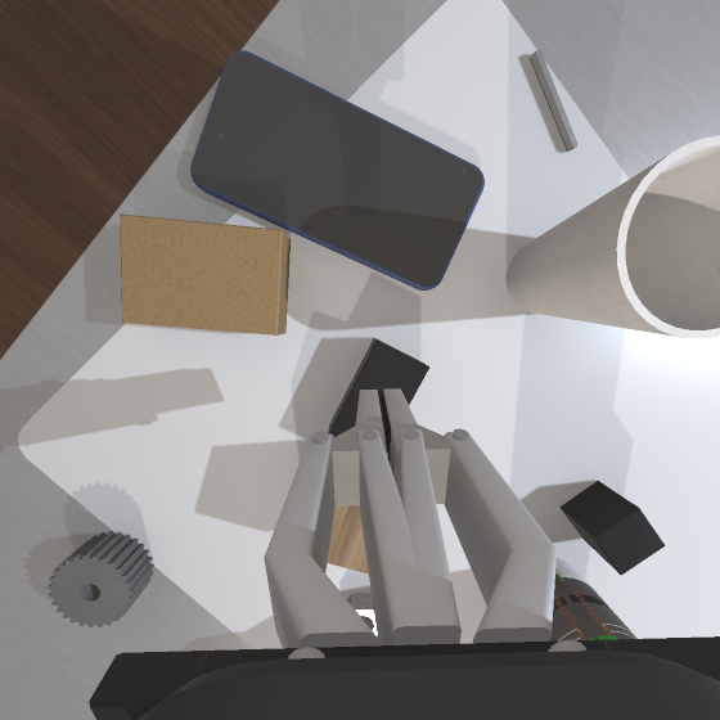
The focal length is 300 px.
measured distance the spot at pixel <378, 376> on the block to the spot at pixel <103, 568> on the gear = 0.211 metres
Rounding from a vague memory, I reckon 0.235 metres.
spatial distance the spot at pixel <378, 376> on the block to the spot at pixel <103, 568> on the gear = 0.211 metres
